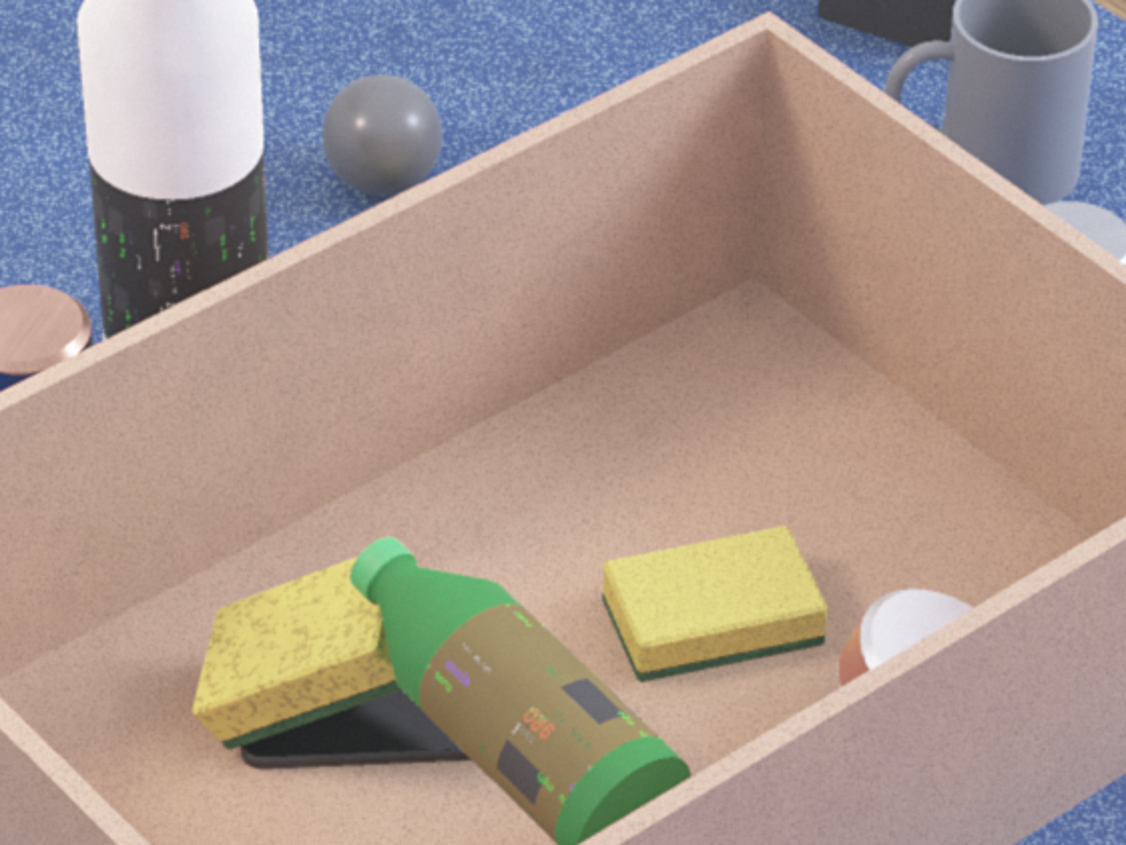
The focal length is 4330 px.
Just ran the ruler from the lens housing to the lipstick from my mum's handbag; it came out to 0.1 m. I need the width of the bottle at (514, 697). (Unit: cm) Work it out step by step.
Distance from the camera ≈ 195.7 cm
Endpoints: (452, 739), (554, 636)
Span in pixels = √((554 − 452)² + (739 − 636)²) = 145 px
Real span = distance from the camera × span in pixels / focal length = 195.7 × 145 / 4330 = 6.6 cm
